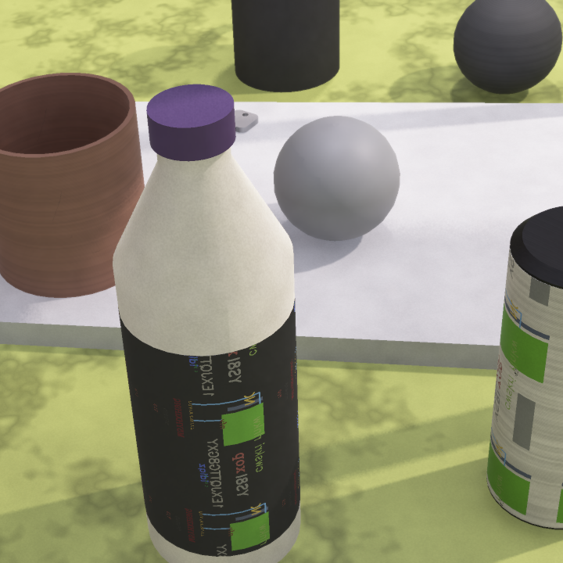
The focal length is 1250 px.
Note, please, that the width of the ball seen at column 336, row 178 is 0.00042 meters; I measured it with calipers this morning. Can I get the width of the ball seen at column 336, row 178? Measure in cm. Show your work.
0.00042 meters can't be right, so I'll go by the picture.
Depth ≈ 65.1 cm
Edges: (274, 178), (399, 178)
Apparent span = 399 − 274 = 125 px
Real span = depth × apparent span ÷ focal length = 65.1 × 125 ÷ 1250 = 6.5 cm
